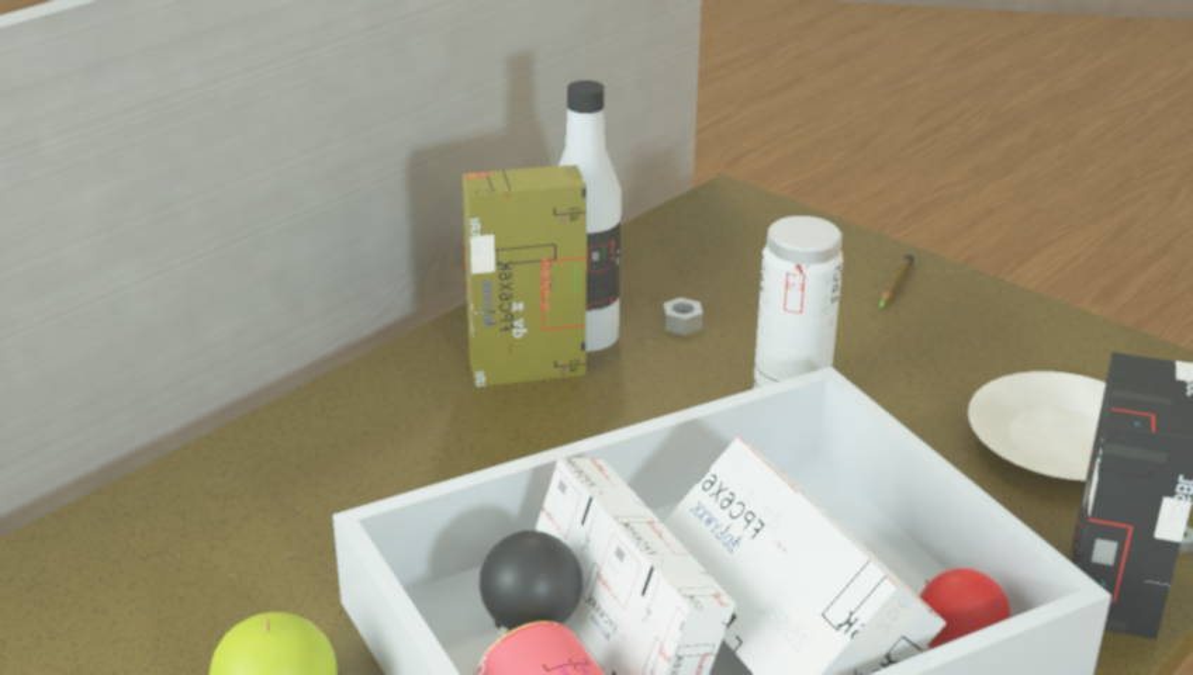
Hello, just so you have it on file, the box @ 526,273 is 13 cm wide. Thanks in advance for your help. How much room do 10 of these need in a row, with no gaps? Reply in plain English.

Going by the figure you gave, it's 130 cm.

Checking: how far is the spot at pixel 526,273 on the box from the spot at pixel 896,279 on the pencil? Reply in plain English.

I get 52.1 cm.

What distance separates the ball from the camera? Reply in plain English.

Depth: 135.3 cm.

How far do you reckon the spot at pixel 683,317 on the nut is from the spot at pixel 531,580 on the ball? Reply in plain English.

Straight line: 61.5 cm.

